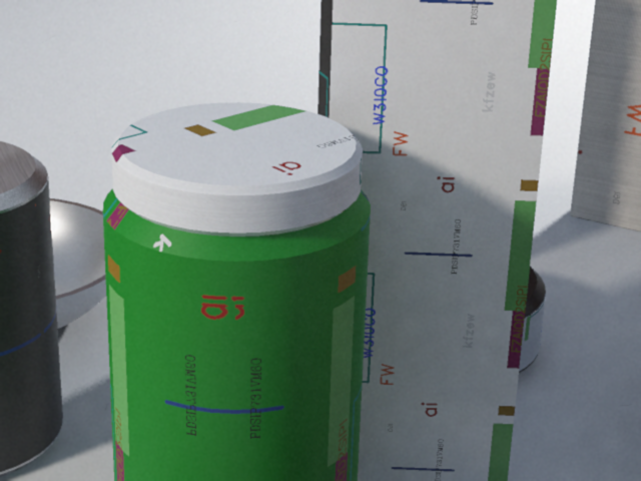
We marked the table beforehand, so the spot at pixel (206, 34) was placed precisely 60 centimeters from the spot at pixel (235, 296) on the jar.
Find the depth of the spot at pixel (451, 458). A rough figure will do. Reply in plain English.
The camera is separated from the spot at pixel (451, 458) by 42 centimeters.

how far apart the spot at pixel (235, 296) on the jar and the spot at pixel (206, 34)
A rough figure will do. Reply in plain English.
The distance from the spot at pixel (235, 296) on the jar to the spot at pixel (206, 34) is 60 centimeters.

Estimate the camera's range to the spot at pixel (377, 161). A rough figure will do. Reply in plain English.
The z-distance from the camera to the spot at pixel (377, 161) is 38 centimeters.

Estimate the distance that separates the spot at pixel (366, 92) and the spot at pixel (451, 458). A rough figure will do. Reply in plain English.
Going straight from the spot at pixel (366, 92) to the spot at pixel (451, 458) covers 12 centimeters.

